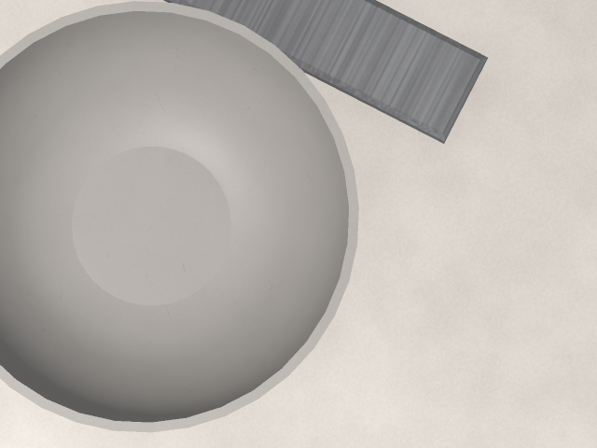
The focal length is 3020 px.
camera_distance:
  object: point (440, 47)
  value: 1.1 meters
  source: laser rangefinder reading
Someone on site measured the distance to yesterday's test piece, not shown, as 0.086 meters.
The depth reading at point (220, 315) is 1.101 meters.
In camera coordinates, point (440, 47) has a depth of 1.1 meters.
